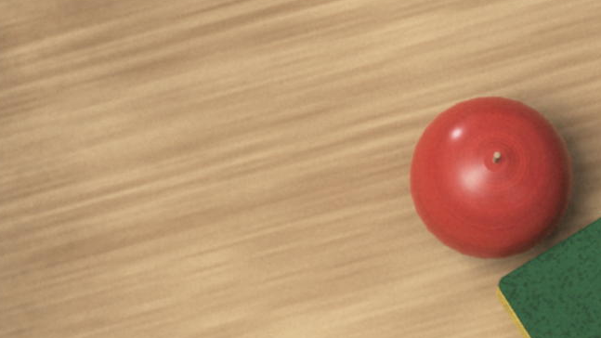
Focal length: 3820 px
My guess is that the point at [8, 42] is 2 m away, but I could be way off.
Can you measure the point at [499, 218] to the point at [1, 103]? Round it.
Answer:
0.2 m
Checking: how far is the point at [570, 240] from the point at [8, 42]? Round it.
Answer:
0.3 m
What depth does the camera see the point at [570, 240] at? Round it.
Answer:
1.6 m
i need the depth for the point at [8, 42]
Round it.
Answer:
1.7 m
